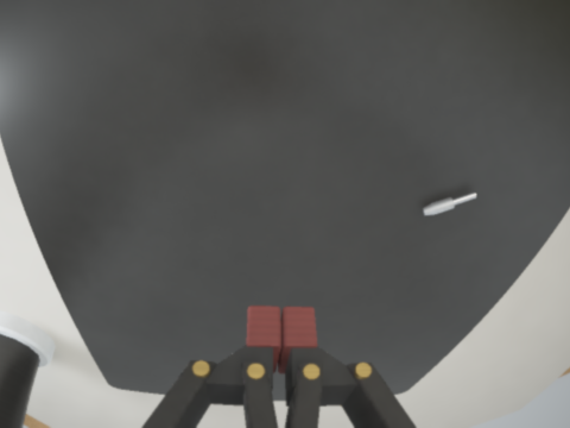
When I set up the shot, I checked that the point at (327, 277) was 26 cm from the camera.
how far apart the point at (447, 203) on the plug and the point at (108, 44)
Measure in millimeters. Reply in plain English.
From the point at (447, 203) on the plug to the point at (108, 44) it is 208 mm.

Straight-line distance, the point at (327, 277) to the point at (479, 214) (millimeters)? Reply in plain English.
Going straight from the point at (327, 277) to the point at (479, 214) covers 119 mm.

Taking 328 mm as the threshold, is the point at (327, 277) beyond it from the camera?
no

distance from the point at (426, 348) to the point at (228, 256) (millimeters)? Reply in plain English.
The vector from the point at (426, 348) to the point at (228, 256) has a length of 263 mm.

